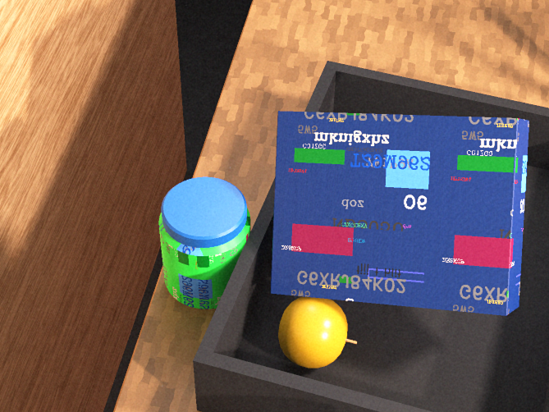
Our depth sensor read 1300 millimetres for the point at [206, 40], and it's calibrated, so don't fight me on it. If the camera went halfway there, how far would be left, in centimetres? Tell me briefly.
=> It works out to 65 centimetres.
